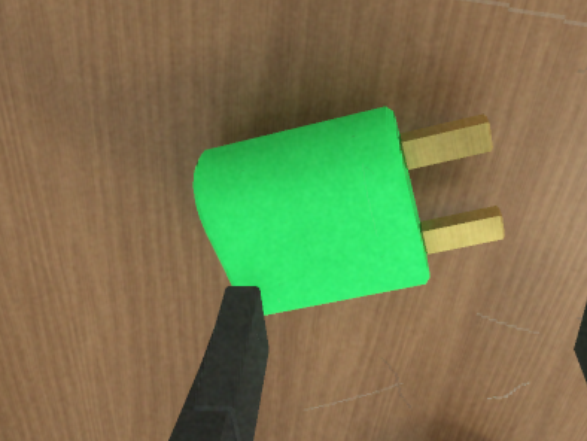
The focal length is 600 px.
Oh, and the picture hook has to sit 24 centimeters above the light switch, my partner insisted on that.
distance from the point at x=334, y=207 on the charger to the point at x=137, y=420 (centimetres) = 11.6
